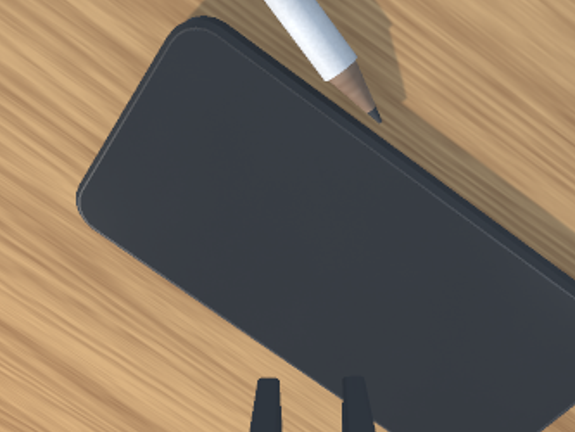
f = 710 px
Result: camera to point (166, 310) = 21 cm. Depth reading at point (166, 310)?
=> 21 cm.
